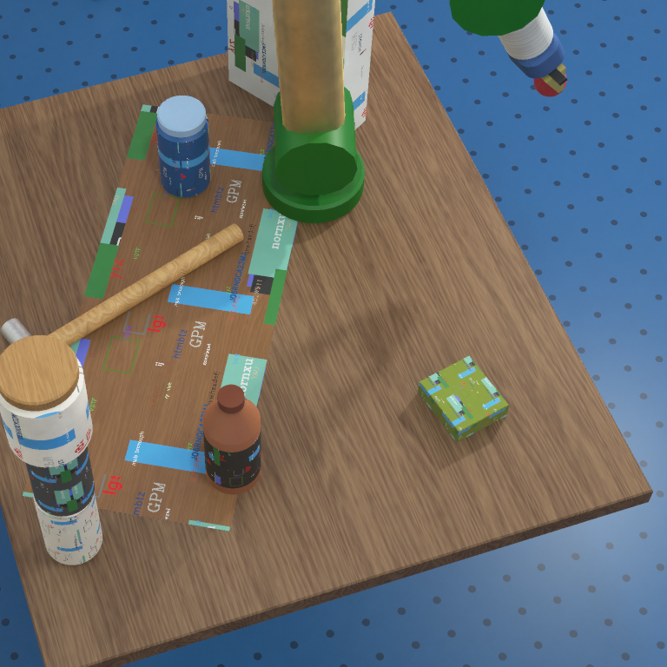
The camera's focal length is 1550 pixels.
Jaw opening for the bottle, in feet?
0.2
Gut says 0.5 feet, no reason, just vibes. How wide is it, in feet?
0.2
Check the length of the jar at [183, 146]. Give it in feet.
0.5
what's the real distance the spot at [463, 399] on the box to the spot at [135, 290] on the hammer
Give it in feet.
1.4
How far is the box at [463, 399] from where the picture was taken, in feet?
6.1
